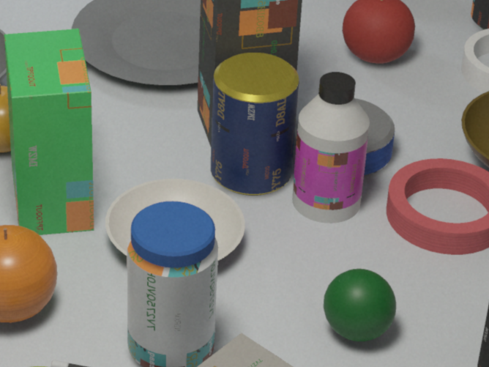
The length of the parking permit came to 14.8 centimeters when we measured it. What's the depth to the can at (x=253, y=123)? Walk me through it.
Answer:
Actual size: about 12.7 cm
Edges: (247, 195), (258, 52)
Size in pixels = sqrt((258 - 247)^2 + (195 - 52)^2) = 143 px
Focal length: about 1490 px
Depth = focal length * actual size / size in pixels = 1490 * 12.7 / 143 = 132.3 cm
